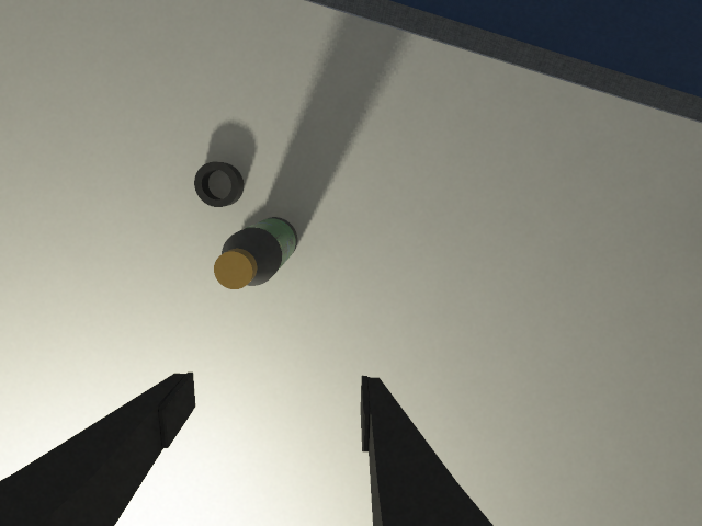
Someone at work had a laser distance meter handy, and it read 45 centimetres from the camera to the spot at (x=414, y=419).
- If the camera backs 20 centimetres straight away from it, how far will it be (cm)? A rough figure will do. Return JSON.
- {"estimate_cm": 65}
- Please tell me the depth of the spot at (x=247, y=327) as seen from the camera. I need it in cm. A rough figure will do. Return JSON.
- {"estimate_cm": 43}
